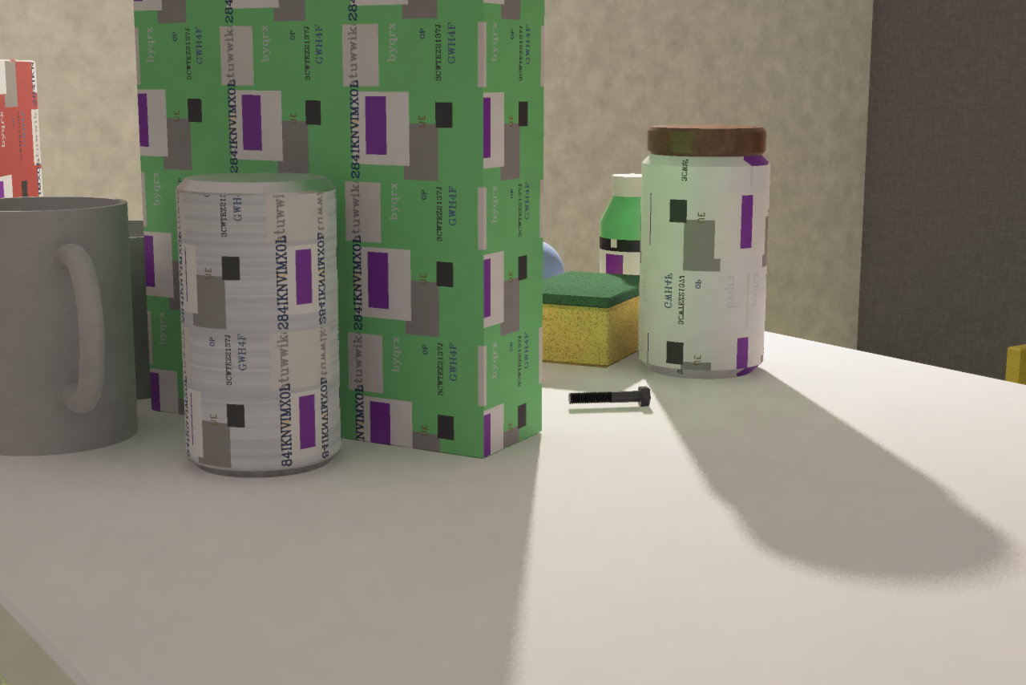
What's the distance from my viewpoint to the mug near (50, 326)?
About 24.4 inches
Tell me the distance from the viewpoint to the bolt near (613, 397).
About 28.4 inches
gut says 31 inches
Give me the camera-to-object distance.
About 28.4 inches
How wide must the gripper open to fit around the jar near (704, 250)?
About 2.7 inches
